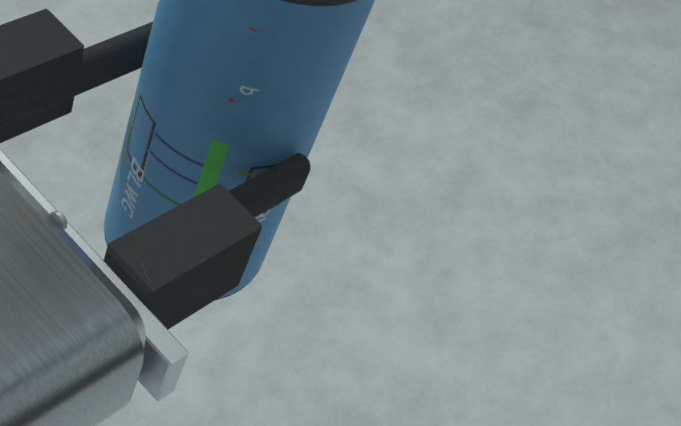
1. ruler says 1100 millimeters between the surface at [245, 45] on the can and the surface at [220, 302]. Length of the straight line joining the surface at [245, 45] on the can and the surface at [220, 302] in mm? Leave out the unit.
1100
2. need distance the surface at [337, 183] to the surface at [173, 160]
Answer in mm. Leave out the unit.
1165
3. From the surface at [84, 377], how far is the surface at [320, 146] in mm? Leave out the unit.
1296
